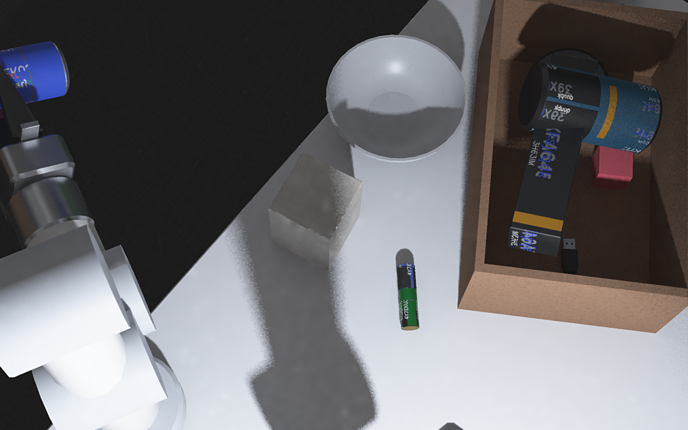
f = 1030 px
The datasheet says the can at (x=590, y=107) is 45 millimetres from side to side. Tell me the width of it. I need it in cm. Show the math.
Actual size = 4.5 cm (from the question)
No estimate is needed, so the answer is 4.5 cm.
